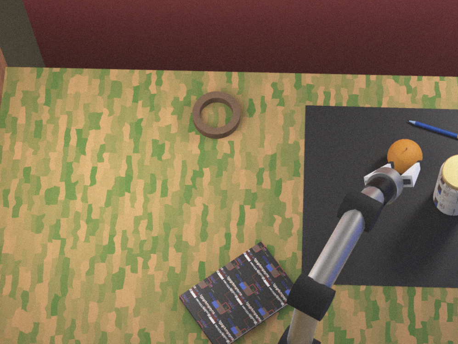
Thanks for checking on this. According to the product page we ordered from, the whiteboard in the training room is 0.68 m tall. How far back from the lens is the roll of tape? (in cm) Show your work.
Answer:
Actual size ≈ 10.8 cm
Endpoints: (192, 115), (240, 115)
Apparent size = 240 - 192 = 48 px
Focal length ≈ 1300 px
Distance from the camera = focal length × actual size / apparent size = 1300 × 10.8 / 48 = 292.5 cm
